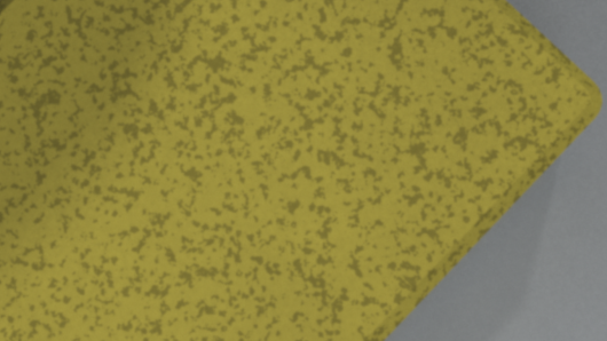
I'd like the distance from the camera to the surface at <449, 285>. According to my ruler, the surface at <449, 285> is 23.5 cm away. 23.5 cm, as you mentioned.
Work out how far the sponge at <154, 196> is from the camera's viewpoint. That's 21 cm.
